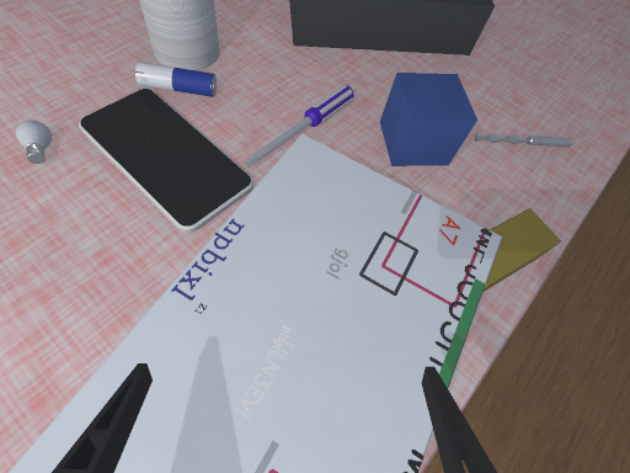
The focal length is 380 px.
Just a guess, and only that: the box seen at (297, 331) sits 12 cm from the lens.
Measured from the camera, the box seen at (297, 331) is 17.3 cm away.
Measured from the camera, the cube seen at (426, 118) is 30.2 cm away.
